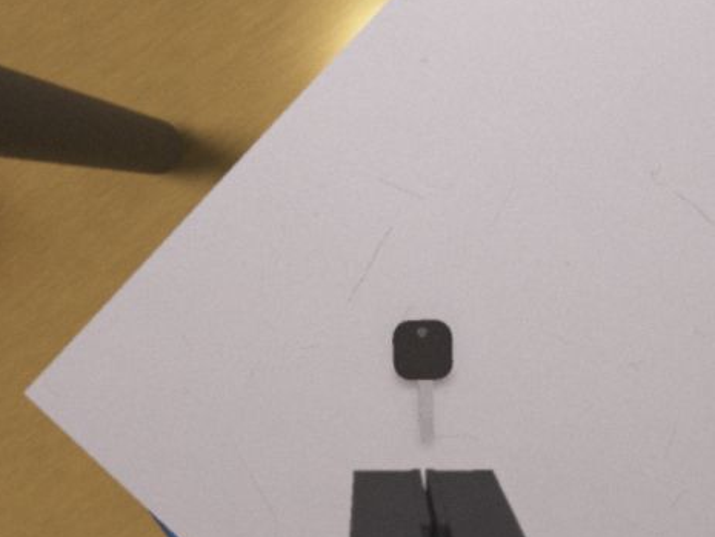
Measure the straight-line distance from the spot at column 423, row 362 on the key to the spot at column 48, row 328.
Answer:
106.7 cm
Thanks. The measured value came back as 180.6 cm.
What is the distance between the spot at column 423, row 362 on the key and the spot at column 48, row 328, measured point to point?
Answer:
180.6 cm
